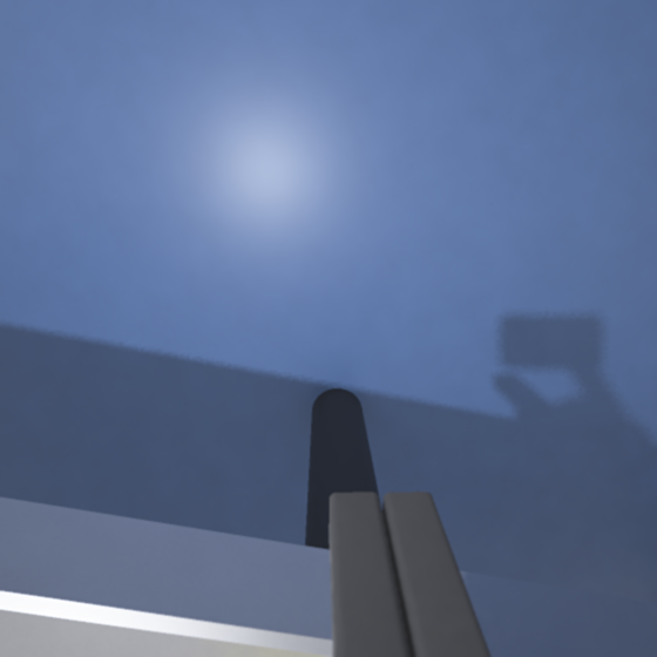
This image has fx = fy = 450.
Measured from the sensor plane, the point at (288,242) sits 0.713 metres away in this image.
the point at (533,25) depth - 0.636 metres
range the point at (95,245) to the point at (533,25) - 0.733 metres
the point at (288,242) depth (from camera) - 0.713 metres
